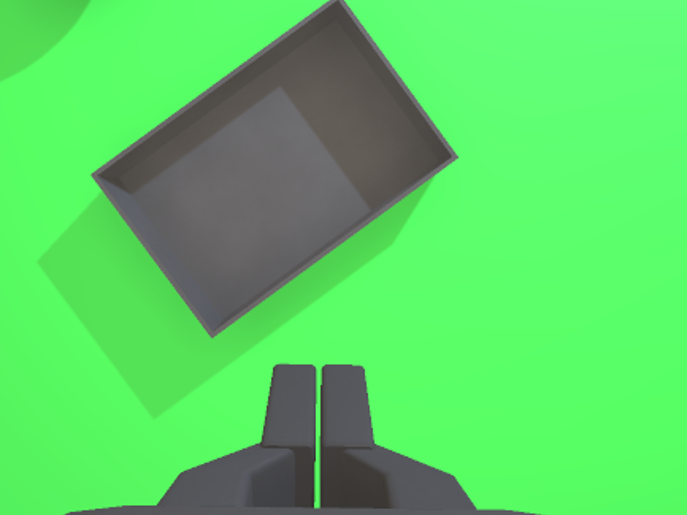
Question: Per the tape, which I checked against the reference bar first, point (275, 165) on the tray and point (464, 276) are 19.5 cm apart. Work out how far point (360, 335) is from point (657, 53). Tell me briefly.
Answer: I get 36.6 cm.

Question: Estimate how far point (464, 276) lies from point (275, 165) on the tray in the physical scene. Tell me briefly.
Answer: 19.5 cm

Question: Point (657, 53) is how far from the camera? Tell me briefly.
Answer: That's 44.7 cm.

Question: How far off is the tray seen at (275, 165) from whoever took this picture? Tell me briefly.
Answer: Depth: 43.8 cm.

